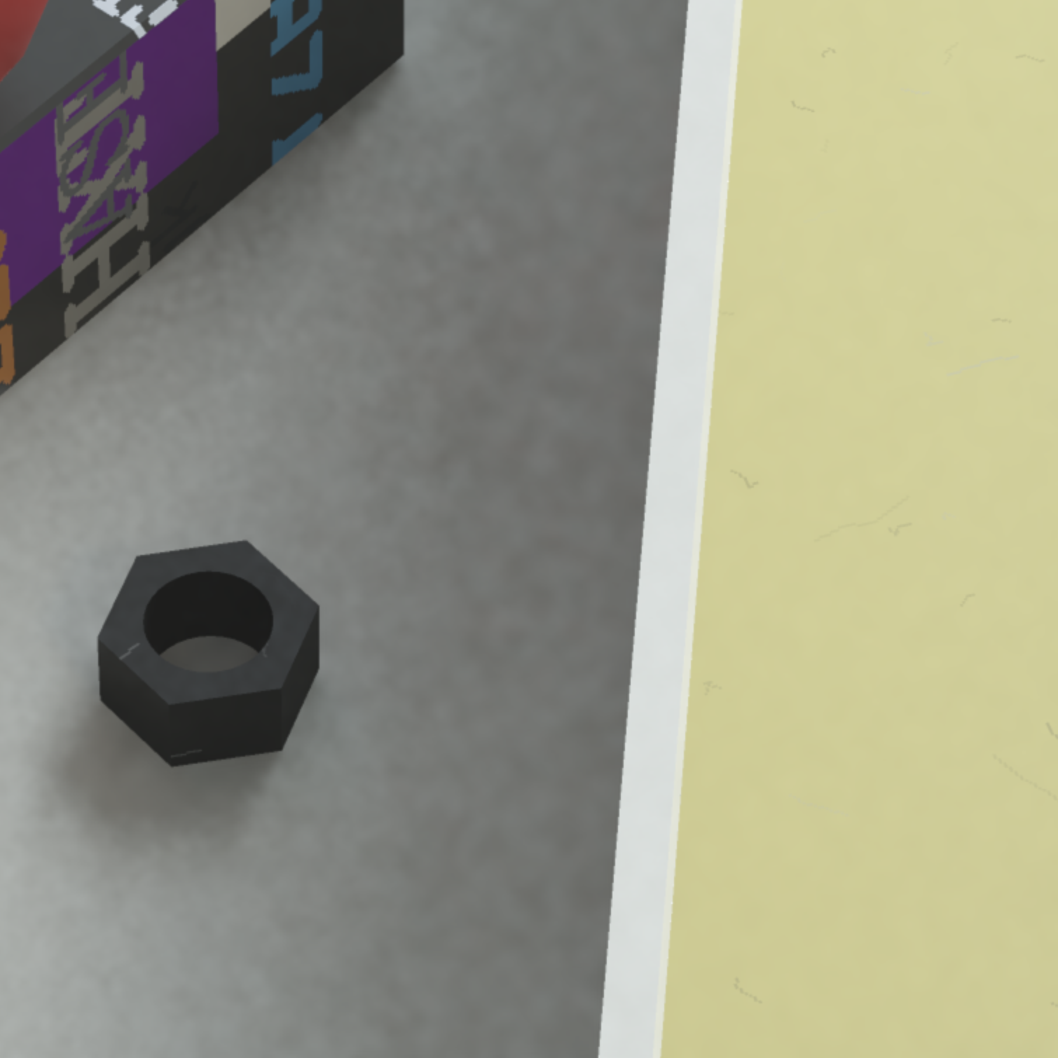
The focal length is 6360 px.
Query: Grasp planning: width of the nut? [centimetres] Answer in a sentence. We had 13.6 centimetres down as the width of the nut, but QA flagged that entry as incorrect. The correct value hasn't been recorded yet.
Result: The true width of the nut is 2.2 centimetres.
